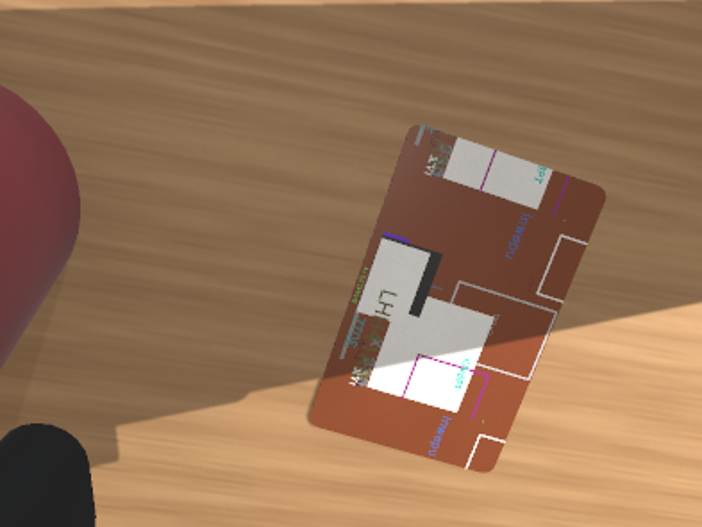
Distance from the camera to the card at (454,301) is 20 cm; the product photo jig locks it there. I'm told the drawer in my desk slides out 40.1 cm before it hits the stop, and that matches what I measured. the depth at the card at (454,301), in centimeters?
20
